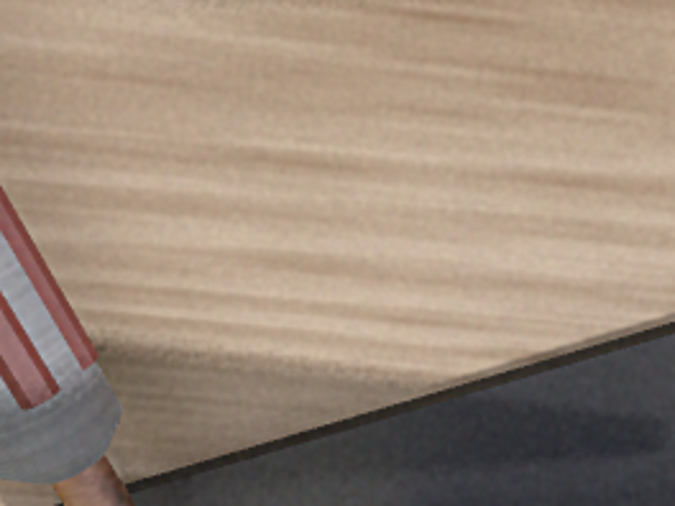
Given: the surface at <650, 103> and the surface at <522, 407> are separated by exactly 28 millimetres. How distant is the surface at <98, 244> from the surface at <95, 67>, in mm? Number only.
14
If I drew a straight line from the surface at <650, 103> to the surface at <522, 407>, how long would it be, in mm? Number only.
28
